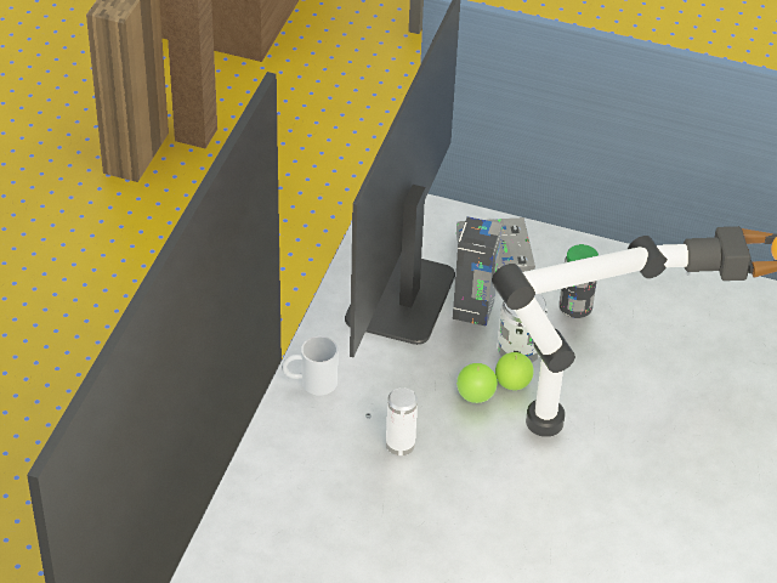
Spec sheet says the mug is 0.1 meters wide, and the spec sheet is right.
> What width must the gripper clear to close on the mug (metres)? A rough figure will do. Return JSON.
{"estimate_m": 0.1}
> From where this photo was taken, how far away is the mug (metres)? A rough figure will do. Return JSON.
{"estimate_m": 3.4}
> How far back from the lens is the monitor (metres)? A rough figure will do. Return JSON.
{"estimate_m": 3.5}
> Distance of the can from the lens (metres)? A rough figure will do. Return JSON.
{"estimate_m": 3.3}
